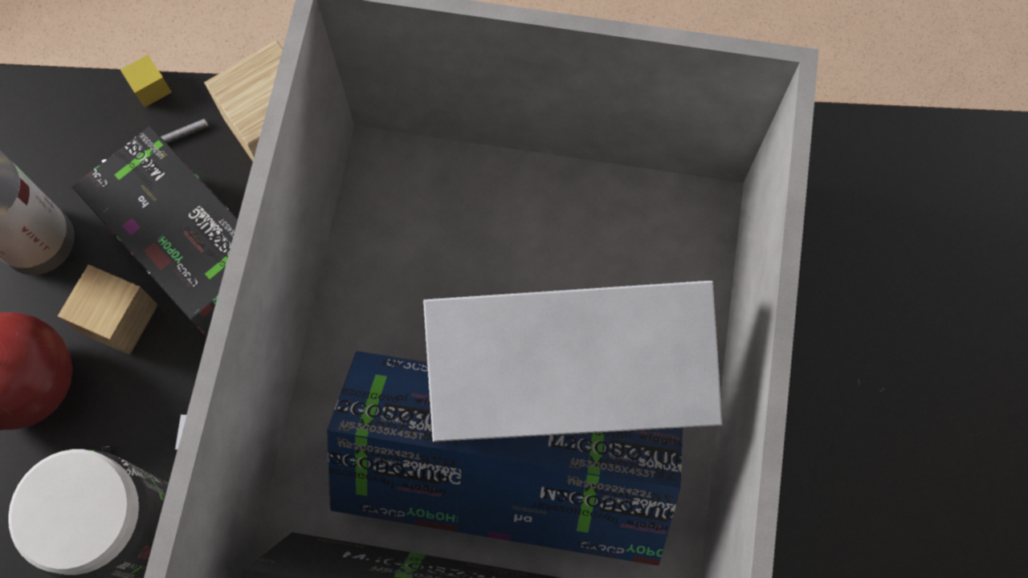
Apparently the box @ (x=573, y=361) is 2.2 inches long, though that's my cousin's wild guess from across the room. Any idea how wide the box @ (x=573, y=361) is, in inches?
3 inches.
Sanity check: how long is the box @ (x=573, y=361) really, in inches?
6 inches.
